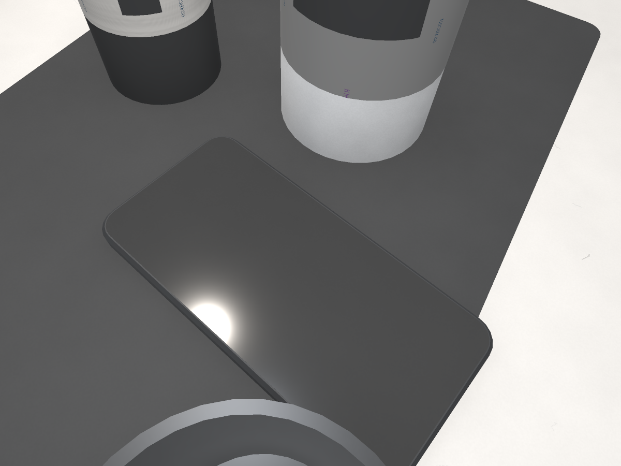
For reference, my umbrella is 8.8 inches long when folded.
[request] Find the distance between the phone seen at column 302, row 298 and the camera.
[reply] 7 inches
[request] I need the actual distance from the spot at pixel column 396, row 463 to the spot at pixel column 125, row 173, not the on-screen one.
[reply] 7 inches
